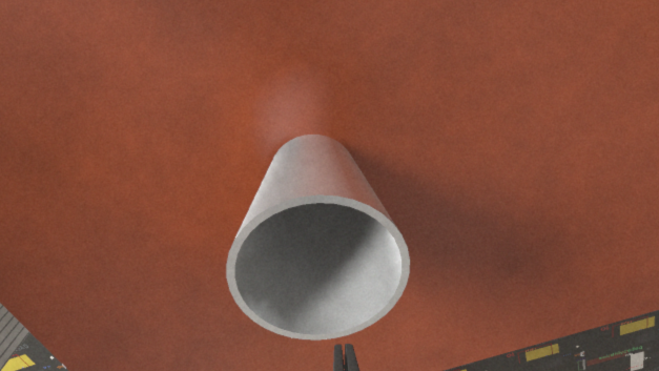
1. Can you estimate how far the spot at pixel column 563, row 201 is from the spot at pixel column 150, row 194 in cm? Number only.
24.2
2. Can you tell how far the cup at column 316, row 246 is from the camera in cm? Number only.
20.4
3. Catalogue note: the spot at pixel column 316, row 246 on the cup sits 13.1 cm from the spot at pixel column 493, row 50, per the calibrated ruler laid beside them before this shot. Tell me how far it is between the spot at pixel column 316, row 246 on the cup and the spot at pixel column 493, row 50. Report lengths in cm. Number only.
13.1
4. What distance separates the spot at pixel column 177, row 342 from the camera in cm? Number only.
27.6
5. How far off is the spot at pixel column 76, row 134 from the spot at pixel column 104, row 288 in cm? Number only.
10.3
